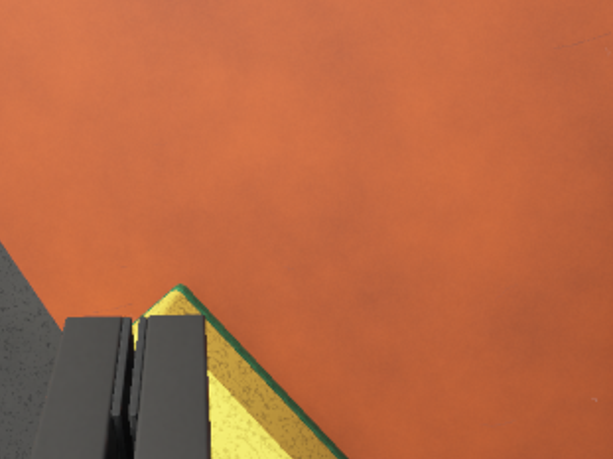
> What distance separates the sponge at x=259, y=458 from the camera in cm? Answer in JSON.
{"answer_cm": 33}
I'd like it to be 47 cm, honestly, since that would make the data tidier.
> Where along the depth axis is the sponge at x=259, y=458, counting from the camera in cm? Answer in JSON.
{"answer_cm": 33}
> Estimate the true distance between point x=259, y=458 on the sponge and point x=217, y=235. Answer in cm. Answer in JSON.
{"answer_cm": 8.4}
